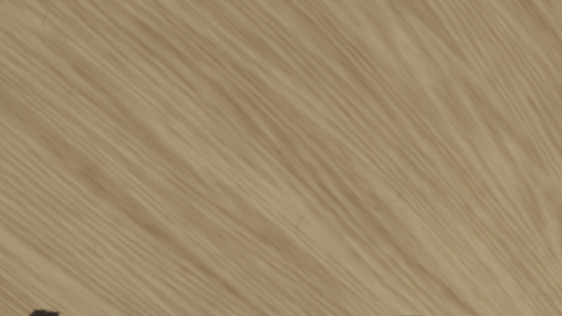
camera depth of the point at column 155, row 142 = 17.3cm
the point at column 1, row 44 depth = 15.7cm
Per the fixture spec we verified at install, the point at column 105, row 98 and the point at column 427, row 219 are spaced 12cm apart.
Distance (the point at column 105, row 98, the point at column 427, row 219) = 12cm
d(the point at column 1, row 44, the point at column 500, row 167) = 17.7cm
